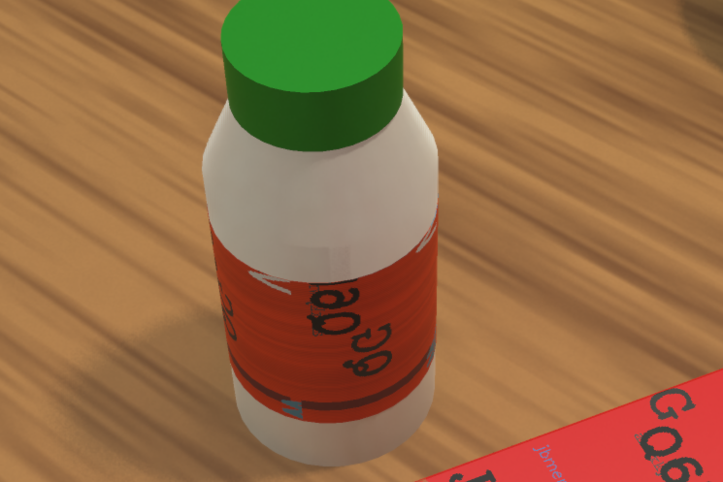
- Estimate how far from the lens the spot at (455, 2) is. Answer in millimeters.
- ~403mm
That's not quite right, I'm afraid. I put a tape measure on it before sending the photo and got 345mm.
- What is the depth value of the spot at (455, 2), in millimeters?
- 345mm
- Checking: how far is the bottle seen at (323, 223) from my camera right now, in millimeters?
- ~216mm
